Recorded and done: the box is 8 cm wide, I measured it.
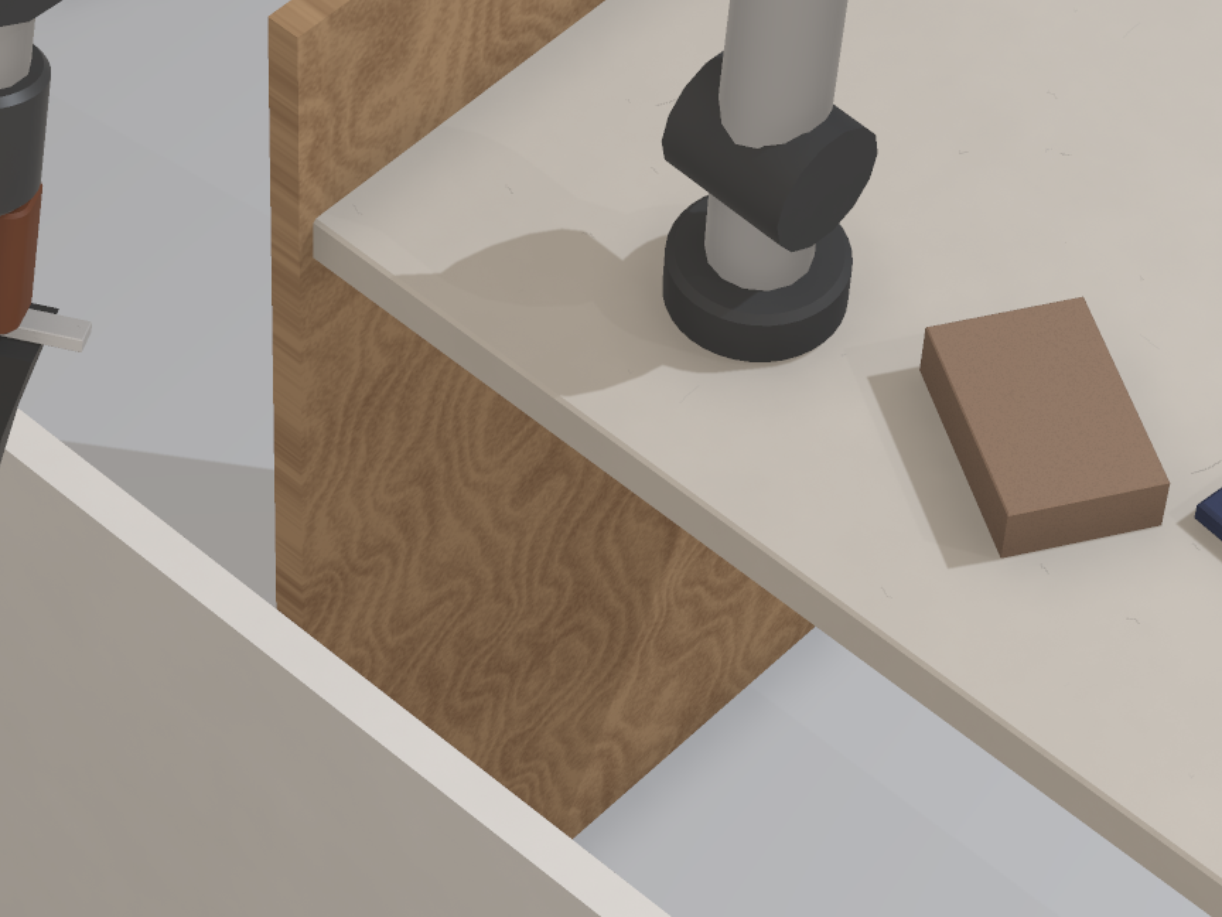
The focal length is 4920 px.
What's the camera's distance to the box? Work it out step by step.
Actual size = 8.0 cm (as stated)
Endpoints: (959, 462), (1126, 390)
Apparent size = √((1126 - 959)² + (462 - 390)²) = 182 px
Distance from the camera = focal length × actual size / apparent size = 4920 × 8.0 / 182 = 216.3 cm
